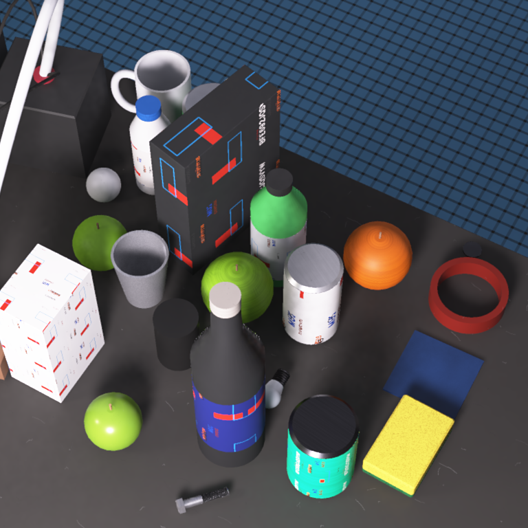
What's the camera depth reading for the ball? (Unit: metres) About 1.69 m.
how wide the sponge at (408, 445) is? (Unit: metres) About 0.07 m.
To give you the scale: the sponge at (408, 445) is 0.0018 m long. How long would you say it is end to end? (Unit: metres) 0.0018 m can't be right. It looks like about 0.1 m.
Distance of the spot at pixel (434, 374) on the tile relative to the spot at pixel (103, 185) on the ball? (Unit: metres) About 0.46 m.
